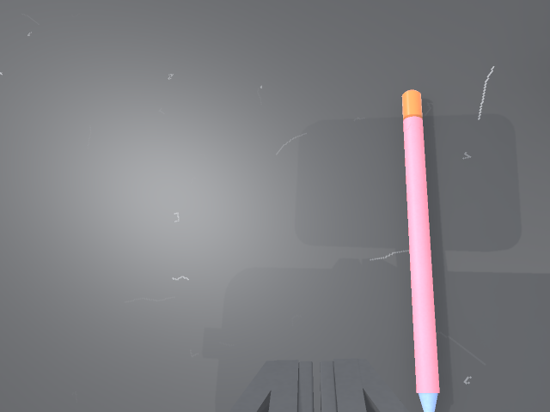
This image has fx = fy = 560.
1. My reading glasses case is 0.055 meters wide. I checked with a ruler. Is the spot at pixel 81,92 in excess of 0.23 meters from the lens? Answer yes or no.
yes
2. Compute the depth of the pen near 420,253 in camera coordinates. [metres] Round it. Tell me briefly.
Maybe 0.18 meters.
